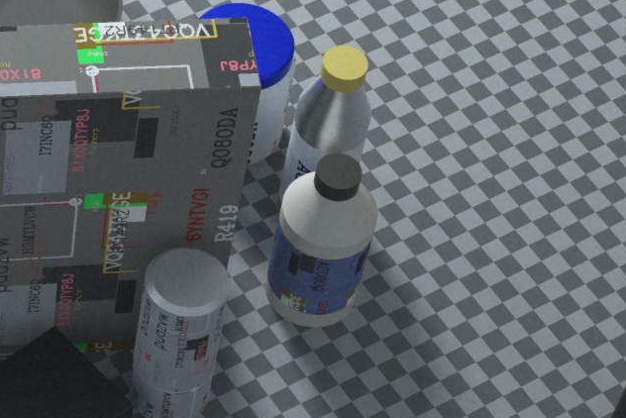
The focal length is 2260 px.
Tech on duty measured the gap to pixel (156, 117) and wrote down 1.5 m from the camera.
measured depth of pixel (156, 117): 1.5 m
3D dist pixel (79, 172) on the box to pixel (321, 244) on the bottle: 0.22 m
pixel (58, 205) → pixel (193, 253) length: 0.1 m
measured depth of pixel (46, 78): 1.47 m
